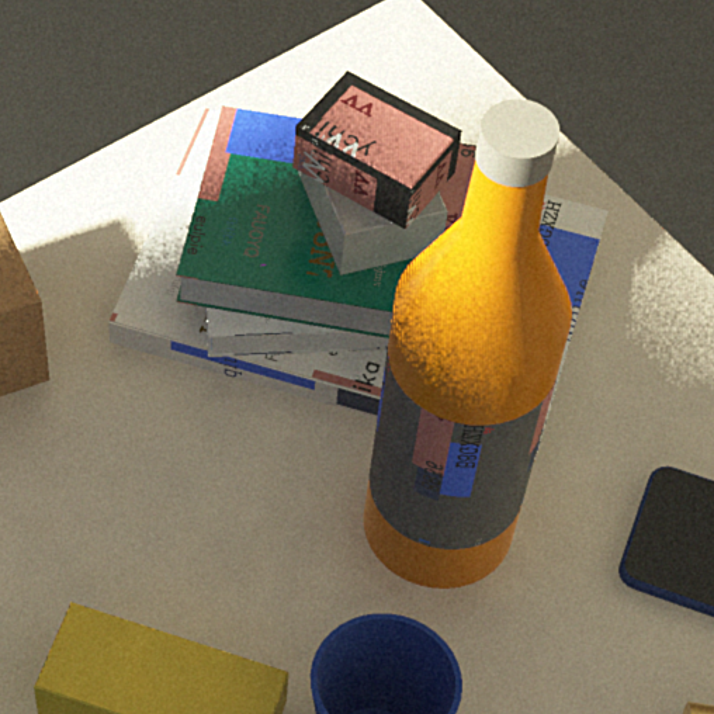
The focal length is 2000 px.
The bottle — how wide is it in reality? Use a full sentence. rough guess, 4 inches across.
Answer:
The bottle measures 3 inches across.
